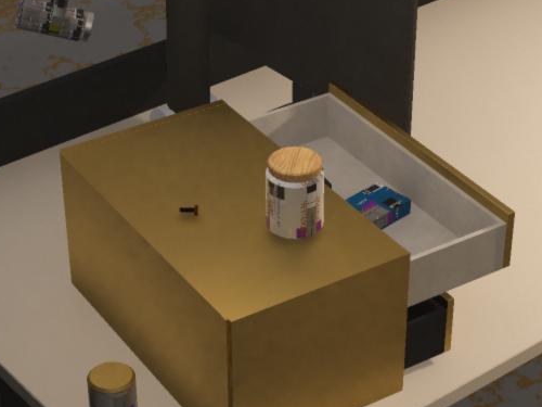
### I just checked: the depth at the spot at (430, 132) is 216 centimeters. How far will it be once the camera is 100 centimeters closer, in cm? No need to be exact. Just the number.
116

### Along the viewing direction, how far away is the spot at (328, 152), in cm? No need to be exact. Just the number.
193

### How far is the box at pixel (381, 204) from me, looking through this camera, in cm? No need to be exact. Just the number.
179

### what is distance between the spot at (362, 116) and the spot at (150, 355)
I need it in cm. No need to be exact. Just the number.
40

